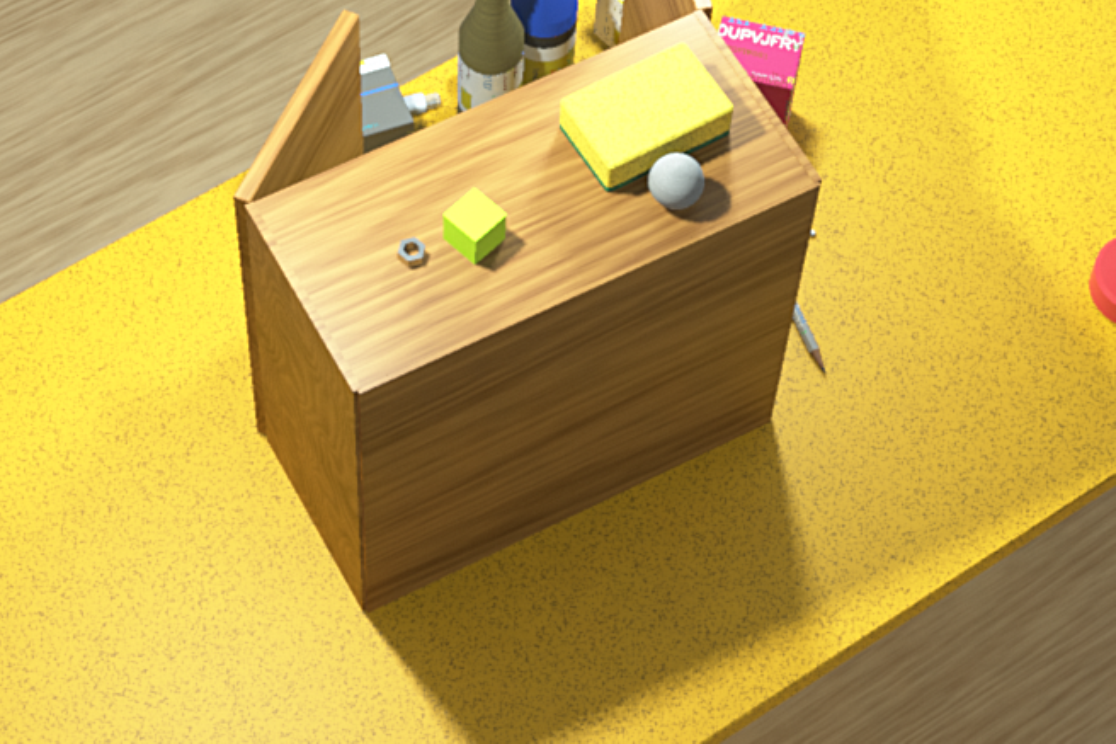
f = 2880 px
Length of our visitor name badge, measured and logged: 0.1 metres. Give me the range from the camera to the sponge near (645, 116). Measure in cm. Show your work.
Physical size: about 11.9 cm
Endpoints: (577, 150), (713, 84)
Size in the image = sqrt((713 - 577)^2 + (150 - 84)^2) = 151 px
Distance from the camera = focal length * physical size / size in the image = 2880 * 11.9 / 151 = 227.0 cm
